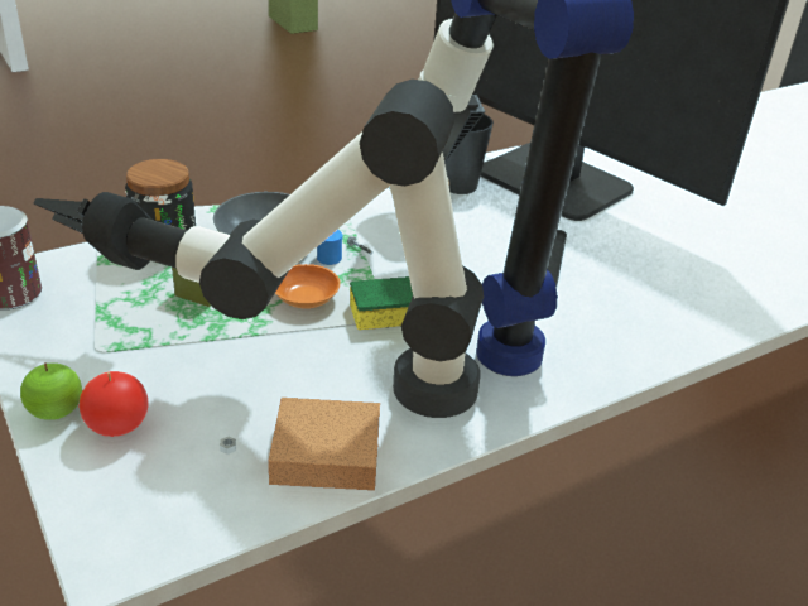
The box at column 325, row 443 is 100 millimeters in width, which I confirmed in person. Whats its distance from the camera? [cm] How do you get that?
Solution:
True span = 10.0 cm (given)
Opposite edges: (273, 440), (376, 446)
Apparent span = √((376 − 273)² + (446 − 440)²) = 103 px
Focal length ≈ 890 px
Depth = focal length × true span / apparent span = 890 × 10.0 / 103 = 86.4 cm
